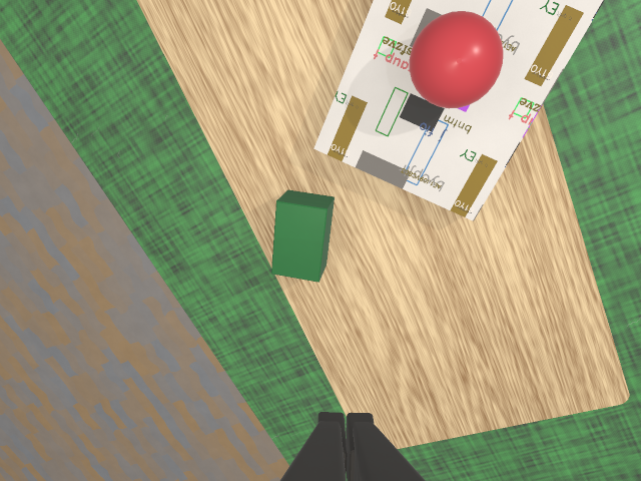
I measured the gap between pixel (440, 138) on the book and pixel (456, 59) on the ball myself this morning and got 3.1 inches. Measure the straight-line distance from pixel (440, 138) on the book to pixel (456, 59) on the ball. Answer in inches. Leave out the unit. 3.1
